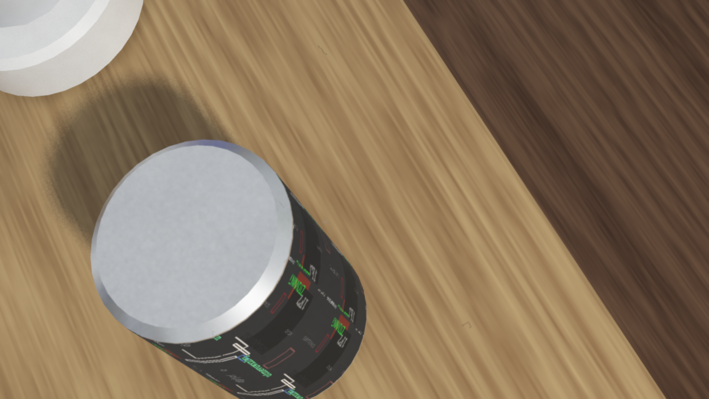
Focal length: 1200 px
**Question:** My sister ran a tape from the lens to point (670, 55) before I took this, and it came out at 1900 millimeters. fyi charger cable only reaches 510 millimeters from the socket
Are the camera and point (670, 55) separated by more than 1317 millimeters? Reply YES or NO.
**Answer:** YES

